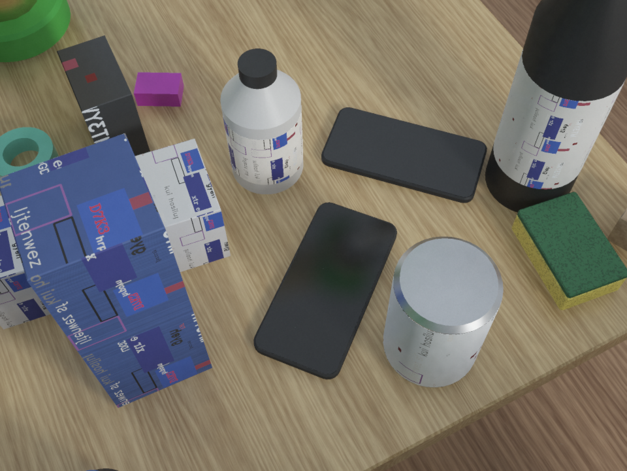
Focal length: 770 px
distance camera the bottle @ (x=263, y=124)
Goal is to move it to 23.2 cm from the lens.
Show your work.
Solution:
True size ~ 6.3 cm
Edges: (224, 127), (301, 114)
Size in pixels = sqrt((301 - 224)**2 + (127 - 114)**2) = 78 px
Depth = focal length * true size / size in pixels = 770 * 6.3 / 78 = 62.2 cm
